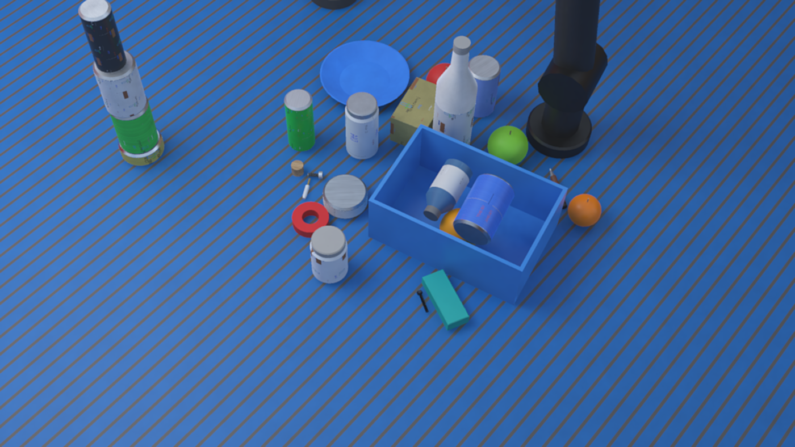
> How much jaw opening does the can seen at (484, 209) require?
0.07 m
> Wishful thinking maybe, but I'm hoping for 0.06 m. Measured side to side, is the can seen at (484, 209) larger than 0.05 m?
Yes
